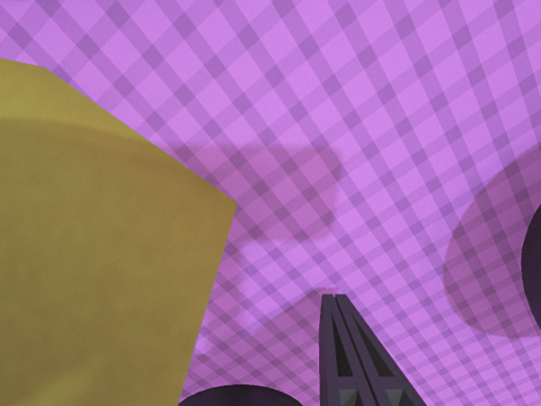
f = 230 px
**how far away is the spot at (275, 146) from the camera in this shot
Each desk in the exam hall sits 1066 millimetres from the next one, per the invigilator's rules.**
64 millimetres

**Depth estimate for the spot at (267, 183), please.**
68 millimetres

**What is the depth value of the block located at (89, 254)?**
27 millimetres

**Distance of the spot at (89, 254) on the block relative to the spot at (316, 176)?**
55 millimetres

